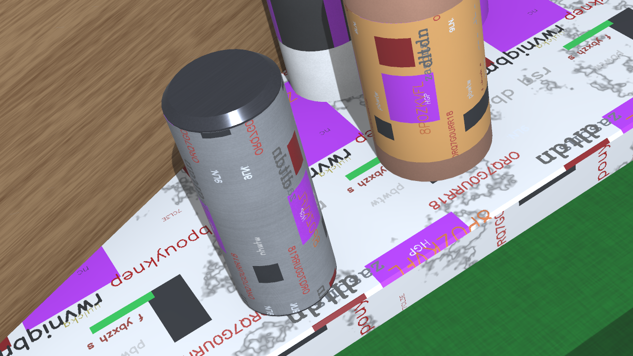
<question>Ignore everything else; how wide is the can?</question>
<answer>0.051 m, roughly.</answer>
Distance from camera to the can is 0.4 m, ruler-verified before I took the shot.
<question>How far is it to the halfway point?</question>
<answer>Going by the figure you gave, it's 0.2 m.</answer>
